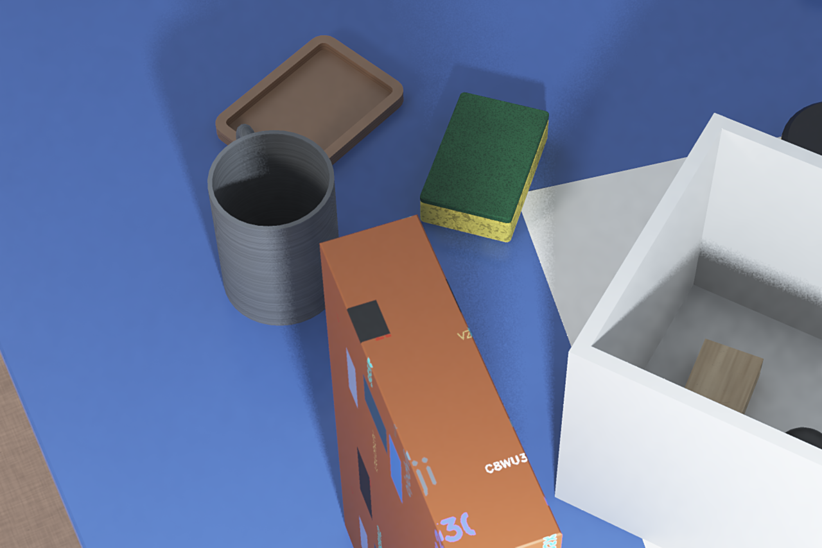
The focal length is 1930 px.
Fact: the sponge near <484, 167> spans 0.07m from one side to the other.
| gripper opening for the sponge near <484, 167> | 0.07m |
